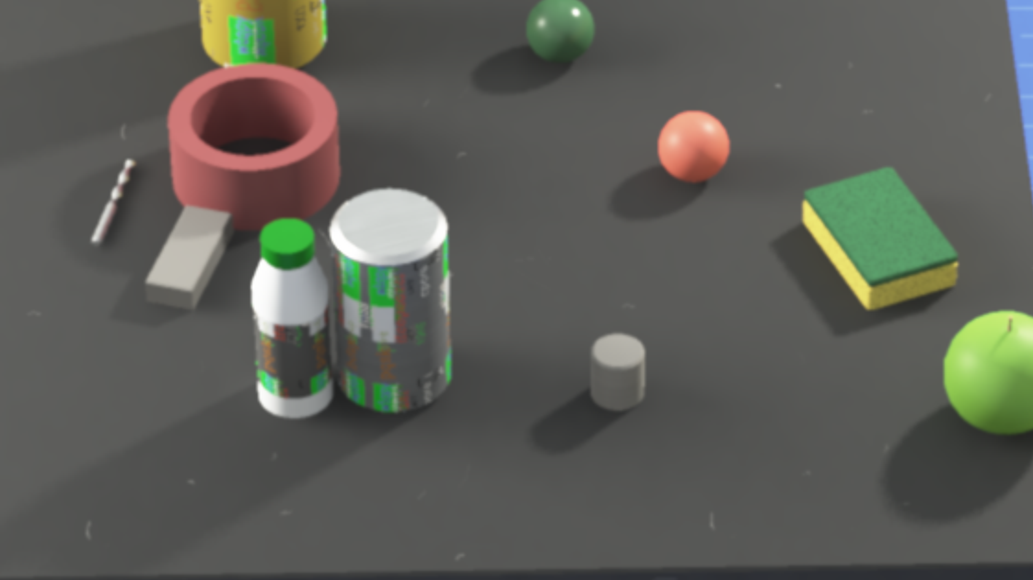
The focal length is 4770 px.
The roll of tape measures 10 cm across.
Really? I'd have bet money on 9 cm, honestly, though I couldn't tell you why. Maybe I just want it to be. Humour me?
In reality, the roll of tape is 10 cm wide.
